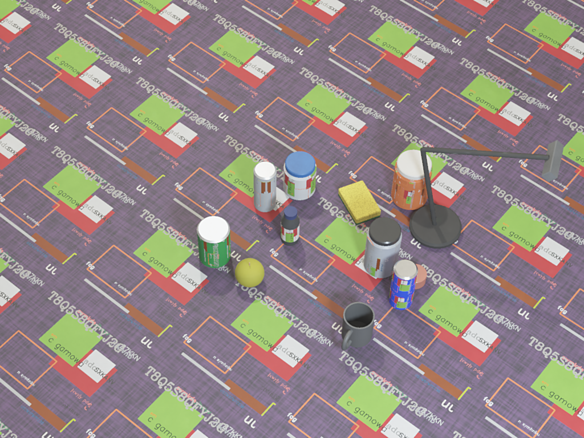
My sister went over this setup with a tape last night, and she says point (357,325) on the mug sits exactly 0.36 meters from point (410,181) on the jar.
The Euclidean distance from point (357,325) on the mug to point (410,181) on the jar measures 0.36 meters.
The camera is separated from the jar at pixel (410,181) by 2.76 meters.
